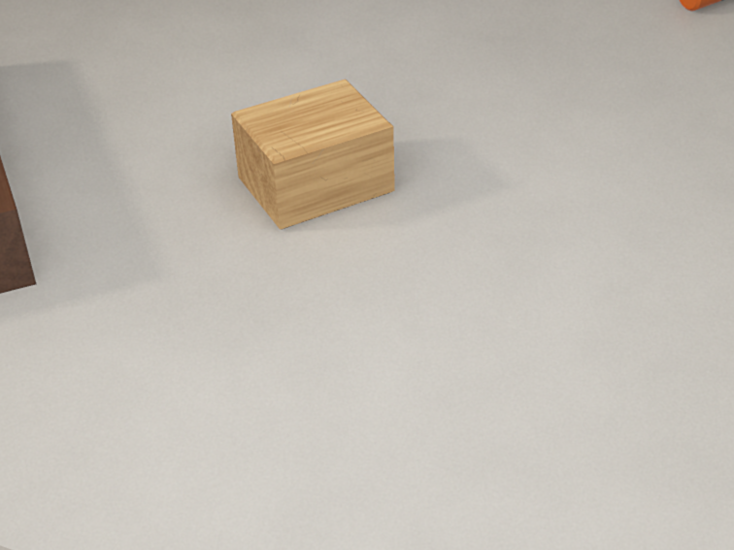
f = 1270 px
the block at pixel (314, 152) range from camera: 34 centimeters
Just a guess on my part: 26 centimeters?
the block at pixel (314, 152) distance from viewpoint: 34 centimeters
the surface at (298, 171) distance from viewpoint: 34 centimeters
